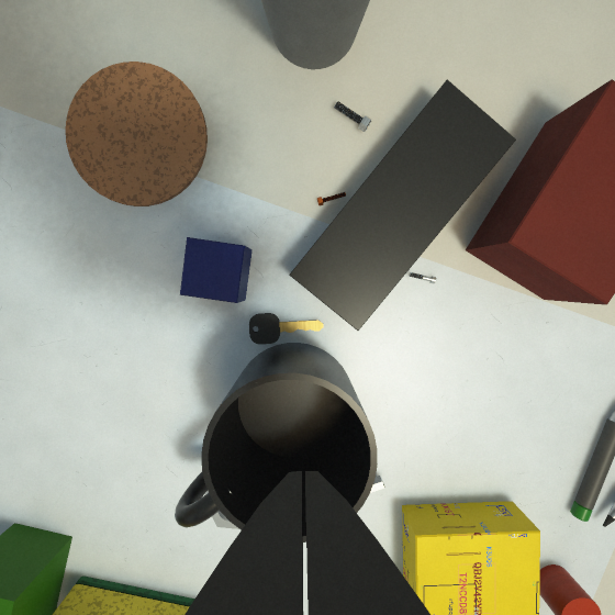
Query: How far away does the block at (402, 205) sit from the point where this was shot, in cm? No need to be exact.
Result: about 22 centimeters
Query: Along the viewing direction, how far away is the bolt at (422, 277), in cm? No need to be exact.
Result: about 25 centimeters
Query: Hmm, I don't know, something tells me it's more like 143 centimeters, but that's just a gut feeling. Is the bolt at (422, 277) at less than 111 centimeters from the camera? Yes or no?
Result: yes
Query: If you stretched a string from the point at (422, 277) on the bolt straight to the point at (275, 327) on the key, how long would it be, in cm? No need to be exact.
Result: about 10 centimeters
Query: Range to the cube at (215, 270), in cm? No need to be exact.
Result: about 22 centimeters
